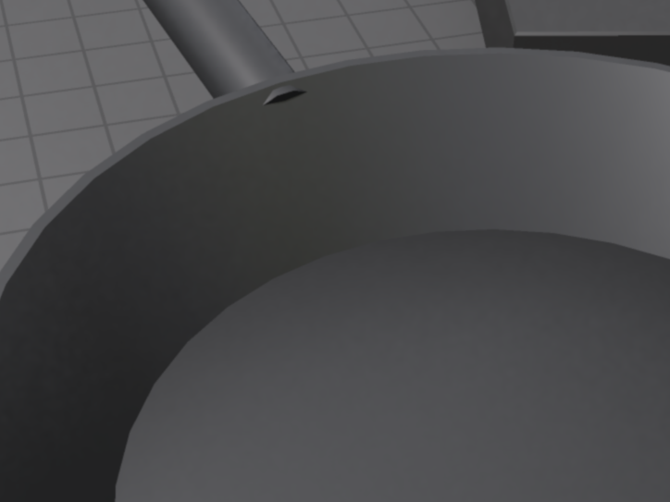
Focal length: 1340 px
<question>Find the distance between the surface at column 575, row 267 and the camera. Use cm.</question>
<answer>I'd say 35.5 cm.</answer>
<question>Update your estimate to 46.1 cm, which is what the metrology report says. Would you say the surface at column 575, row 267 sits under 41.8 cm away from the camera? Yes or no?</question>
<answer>No.</answer>
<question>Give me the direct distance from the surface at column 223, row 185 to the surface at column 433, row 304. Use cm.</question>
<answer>It comes to 8 cm.</answer>
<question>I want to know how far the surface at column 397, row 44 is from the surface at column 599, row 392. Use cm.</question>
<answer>It comes to 22.3 cm.</answer>
